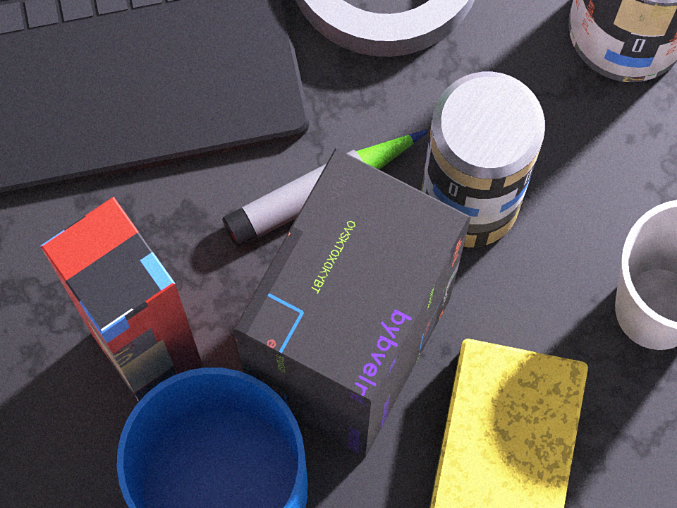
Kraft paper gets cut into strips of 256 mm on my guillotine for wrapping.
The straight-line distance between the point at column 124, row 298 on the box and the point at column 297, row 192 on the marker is 202 mm.
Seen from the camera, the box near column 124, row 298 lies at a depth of 831 mm.
